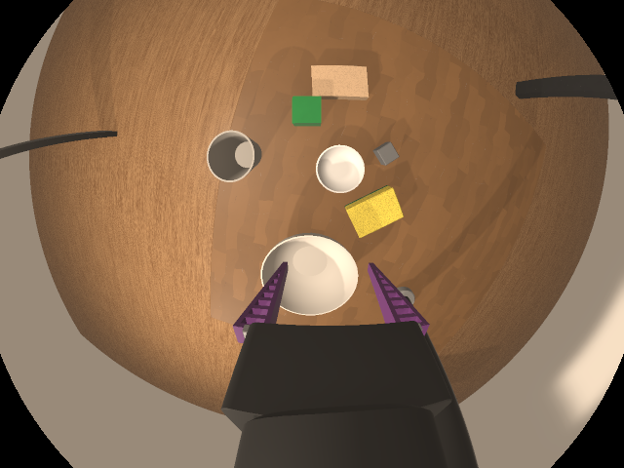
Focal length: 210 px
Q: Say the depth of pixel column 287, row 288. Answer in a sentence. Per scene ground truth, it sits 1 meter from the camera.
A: The stated value is 1 meter.
